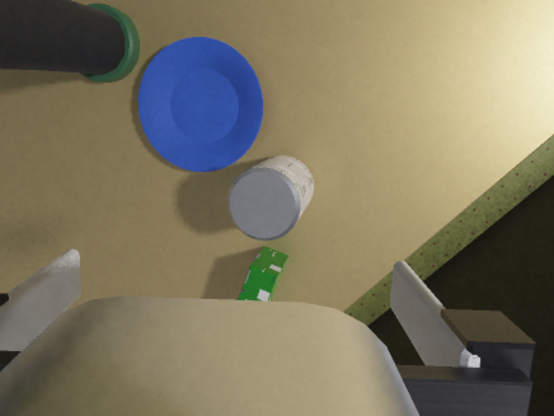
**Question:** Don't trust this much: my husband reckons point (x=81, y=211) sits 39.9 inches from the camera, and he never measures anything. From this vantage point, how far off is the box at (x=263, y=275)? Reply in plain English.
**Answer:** Measured from the camera, the box at (x=263, y=275) is 19.9 inches away.

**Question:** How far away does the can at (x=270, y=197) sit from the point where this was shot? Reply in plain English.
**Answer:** Seen from the camera, the can at (x=270, y=197) lies at a depth of 17.4 inches.

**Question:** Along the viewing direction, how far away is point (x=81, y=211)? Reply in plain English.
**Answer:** Along the camera's viewing axis, point (x=81, y=211) is 24.3 inches out.

